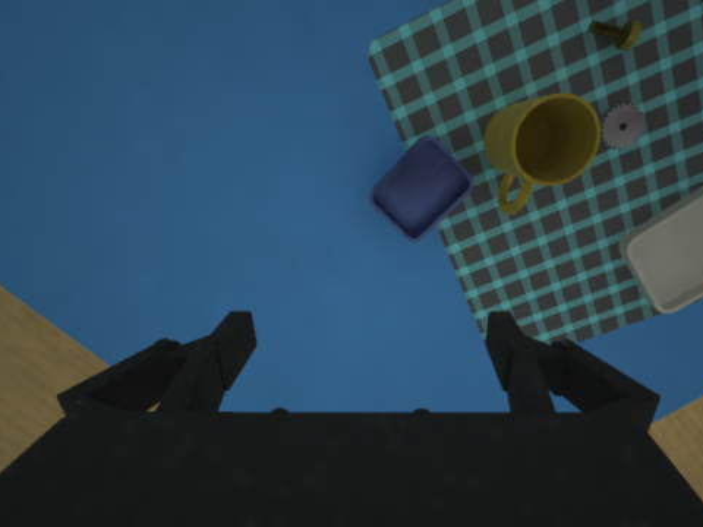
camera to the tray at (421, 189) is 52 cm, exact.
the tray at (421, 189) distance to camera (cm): 52
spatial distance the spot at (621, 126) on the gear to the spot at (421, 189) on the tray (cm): 29.8
